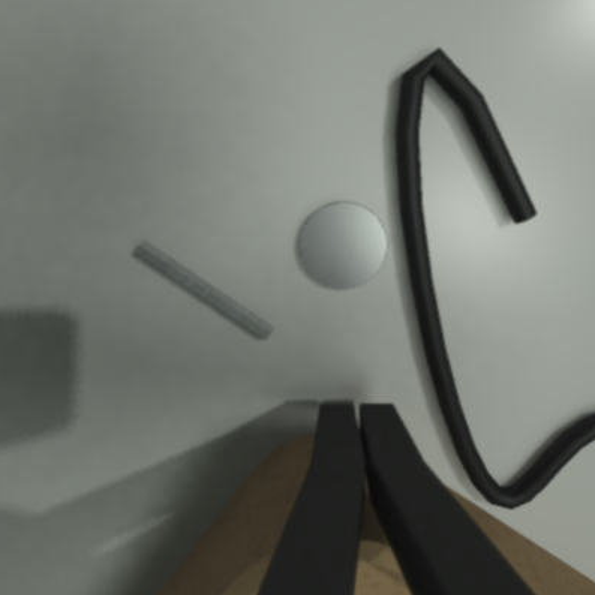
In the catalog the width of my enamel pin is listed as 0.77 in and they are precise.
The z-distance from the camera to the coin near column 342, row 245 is 4.4 in.
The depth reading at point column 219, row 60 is 4.1 in.
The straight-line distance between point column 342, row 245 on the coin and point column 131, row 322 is 2.3 in.
